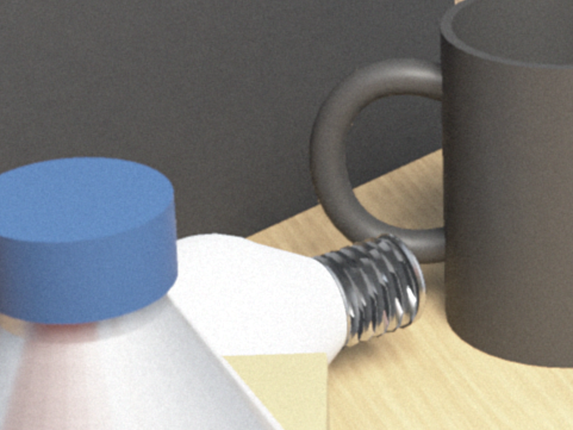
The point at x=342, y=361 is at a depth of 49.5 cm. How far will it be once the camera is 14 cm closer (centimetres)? That would be 35.5 cm.
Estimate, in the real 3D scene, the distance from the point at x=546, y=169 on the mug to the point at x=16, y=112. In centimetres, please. Straight line: 11.2 cm.
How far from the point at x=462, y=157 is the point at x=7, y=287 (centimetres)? 23.2 cm
